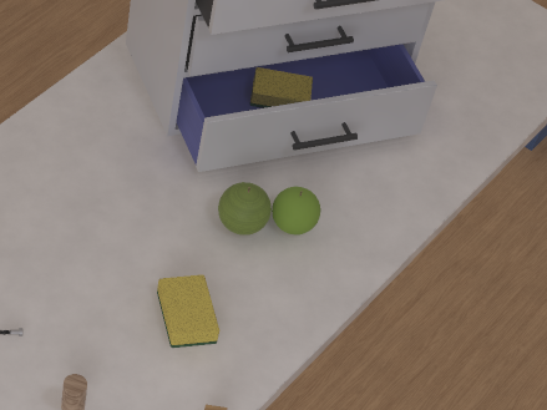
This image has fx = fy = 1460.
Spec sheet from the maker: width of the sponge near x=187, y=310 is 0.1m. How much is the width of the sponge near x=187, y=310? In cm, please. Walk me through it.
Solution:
Real span ~ 10.0 cm (as stated)
There's nothing to calculate: the width is 10.0 cm.
